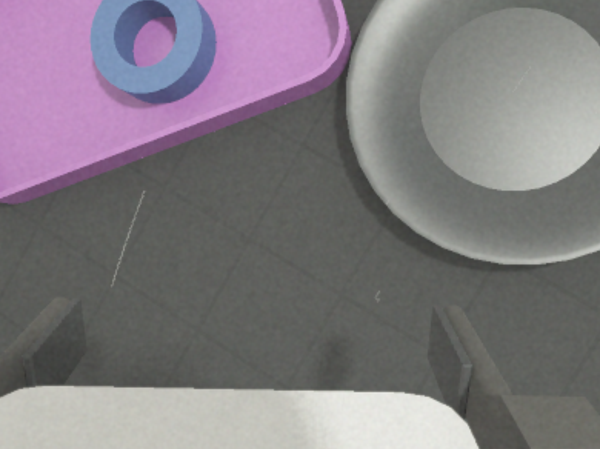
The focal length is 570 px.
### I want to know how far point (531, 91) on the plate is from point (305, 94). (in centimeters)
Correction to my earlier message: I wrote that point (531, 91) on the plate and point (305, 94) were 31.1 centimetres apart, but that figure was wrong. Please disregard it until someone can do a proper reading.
10.1 centimetres.

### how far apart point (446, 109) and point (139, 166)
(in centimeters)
15.3 centimetres.

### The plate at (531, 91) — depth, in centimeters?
24.9 centimetres.

